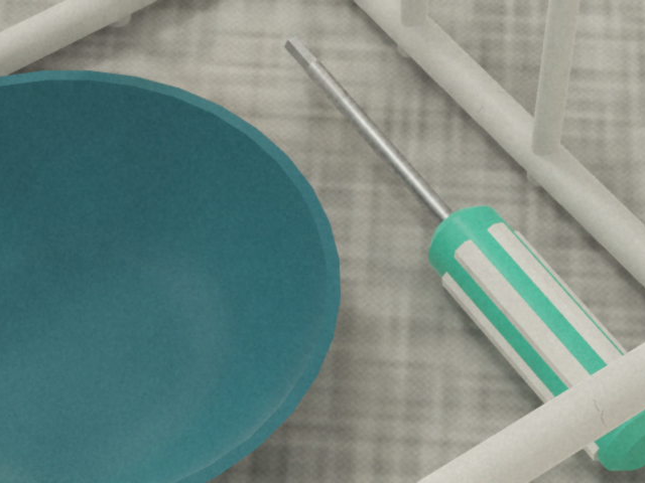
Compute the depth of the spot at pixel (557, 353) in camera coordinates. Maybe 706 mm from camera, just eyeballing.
546 mm
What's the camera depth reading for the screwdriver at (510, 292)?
556 mm
